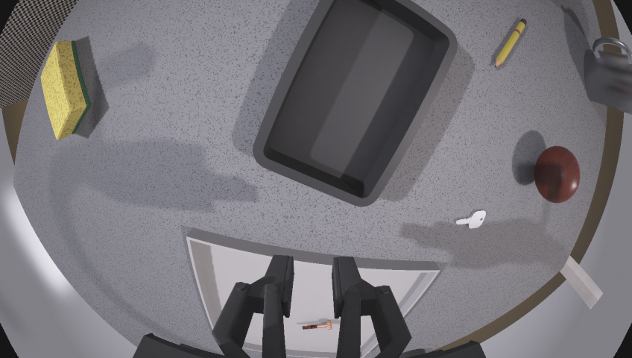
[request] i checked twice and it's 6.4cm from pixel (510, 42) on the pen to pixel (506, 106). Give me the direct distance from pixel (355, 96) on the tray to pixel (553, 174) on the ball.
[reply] about 22.9cm
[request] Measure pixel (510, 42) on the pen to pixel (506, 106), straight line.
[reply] 6.4cm
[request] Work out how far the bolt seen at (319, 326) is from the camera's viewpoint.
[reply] about 24.9cm
